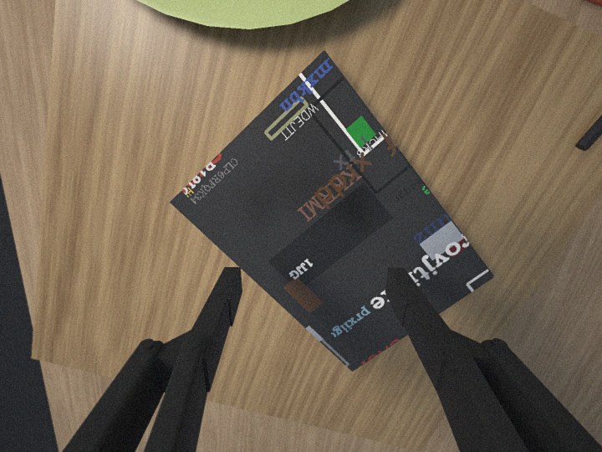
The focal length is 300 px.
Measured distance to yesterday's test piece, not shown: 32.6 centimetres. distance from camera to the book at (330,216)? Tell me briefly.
The z-distance from the camera to the book at (330,216) is 19.6 centimetres.
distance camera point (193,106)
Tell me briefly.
Point (193,106) sits 19.5 centimetres from the camera.
